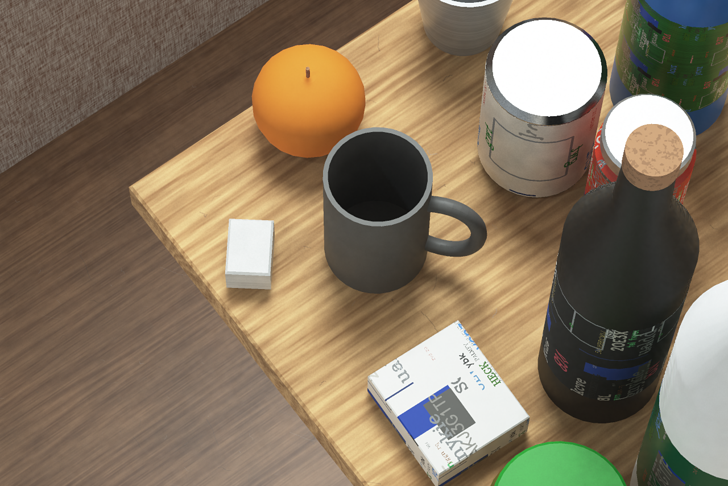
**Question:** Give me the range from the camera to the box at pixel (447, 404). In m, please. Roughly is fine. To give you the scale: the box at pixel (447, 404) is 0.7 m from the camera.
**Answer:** 0.7 m

